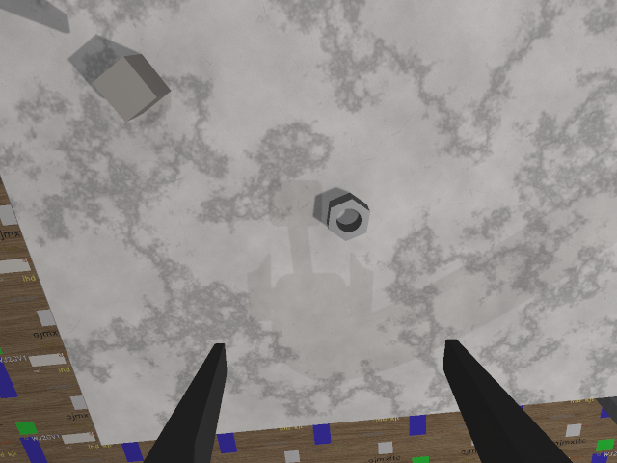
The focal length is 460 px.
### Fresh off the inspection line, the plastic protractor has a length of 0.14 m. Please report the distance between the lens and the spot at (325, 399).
0.469 m

